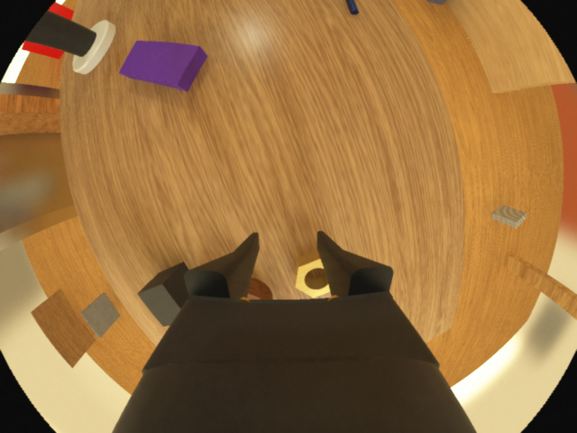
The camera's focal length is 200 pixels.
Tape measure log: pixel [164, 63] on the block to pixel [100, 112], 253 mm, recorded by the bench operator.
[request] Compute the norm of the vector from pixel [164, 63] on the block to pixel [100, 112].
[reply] 253 mm
